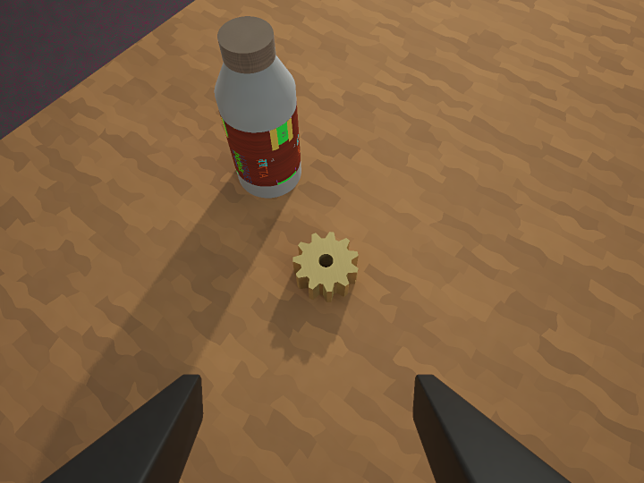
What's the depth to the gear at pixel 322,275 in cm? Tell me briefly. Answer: It's roughly 27.4cm from the lens.
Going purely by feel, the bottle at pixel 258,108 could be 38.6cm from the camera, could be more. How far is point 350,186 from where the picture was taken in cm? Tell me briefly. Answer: Depth: 33cm.
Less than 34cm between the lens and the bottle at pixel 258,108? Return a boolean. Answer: True
